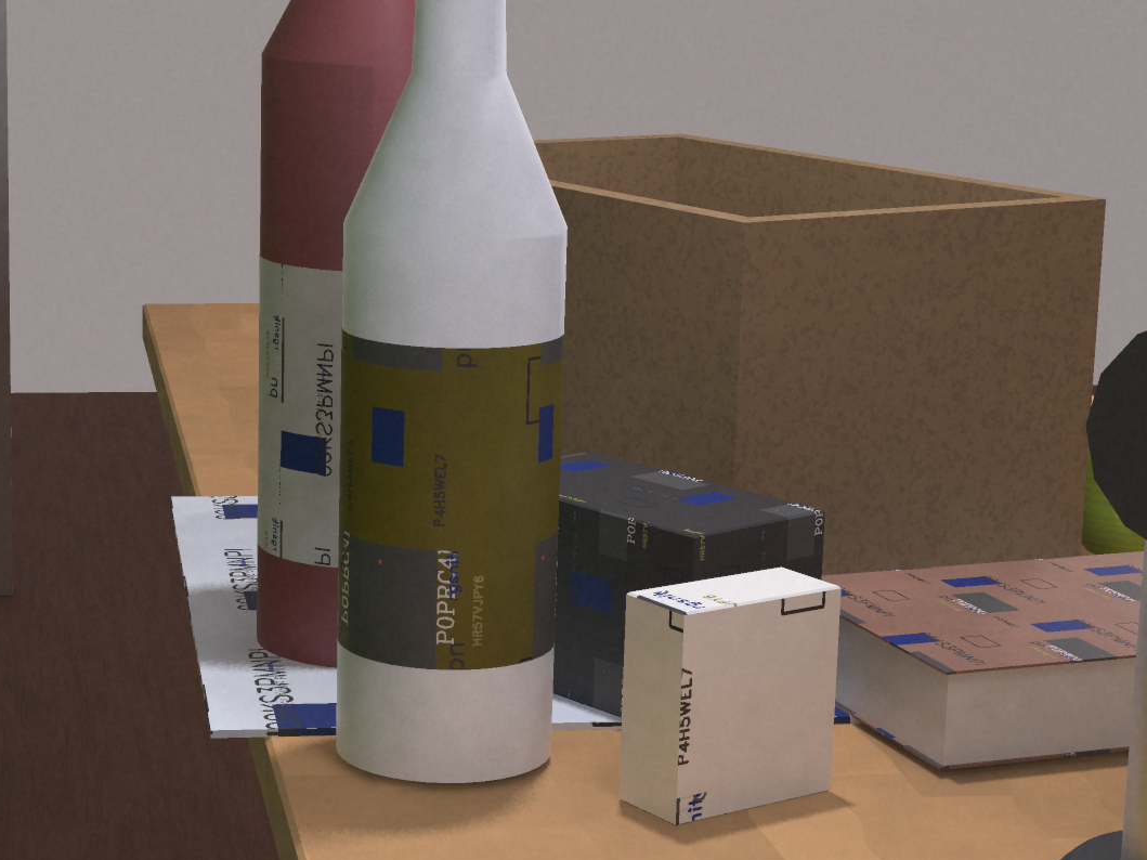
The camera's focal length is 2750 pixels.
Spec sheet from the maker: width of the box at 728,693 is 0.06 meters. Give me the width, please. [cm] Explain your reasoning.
Actual size: about 6.0 cm (from the question)
Answer: 6.0 cm
